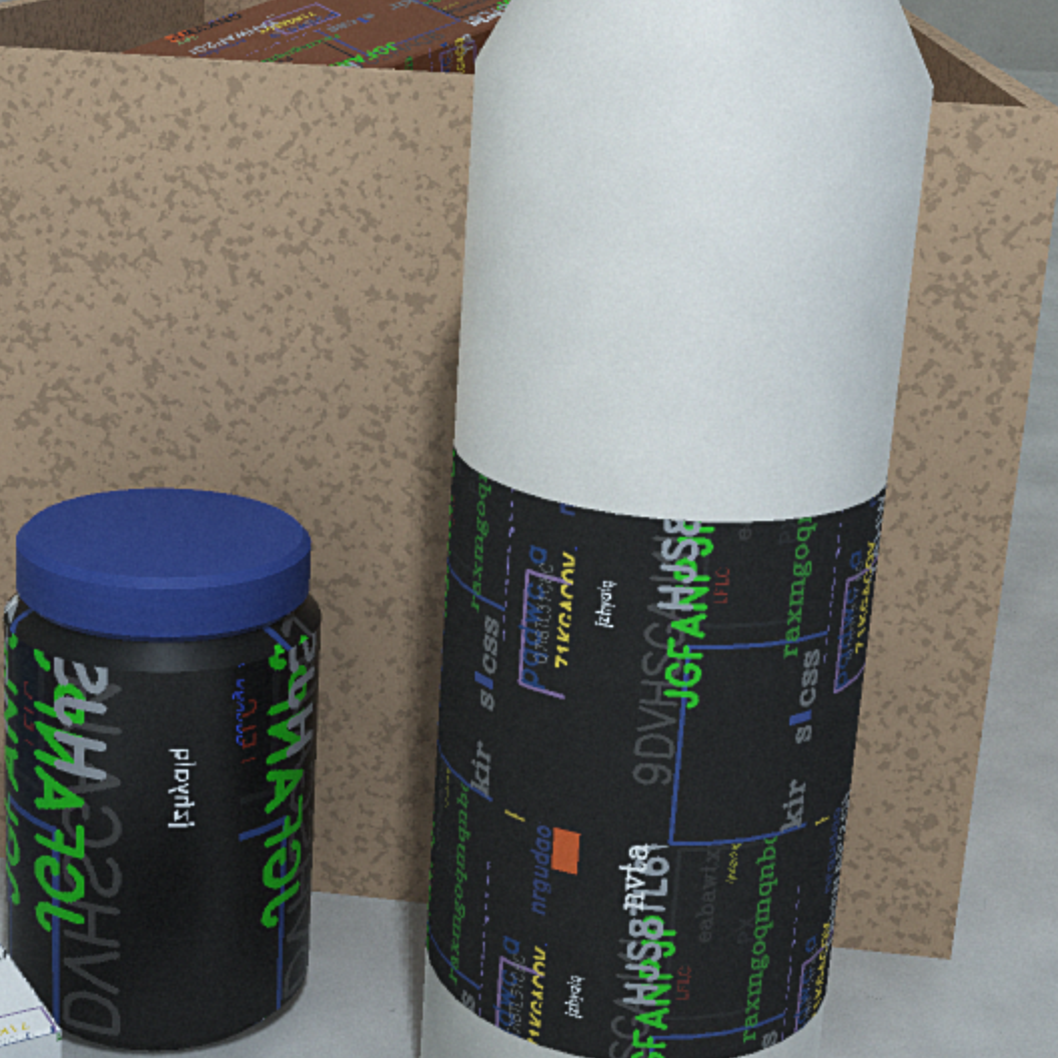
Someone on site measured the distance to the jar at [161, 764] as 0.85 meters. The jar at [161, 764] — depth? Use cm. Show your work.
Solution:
Distance from the camera ≈ 85.0 cm (from the question)
So the depth is 85.0 cm.
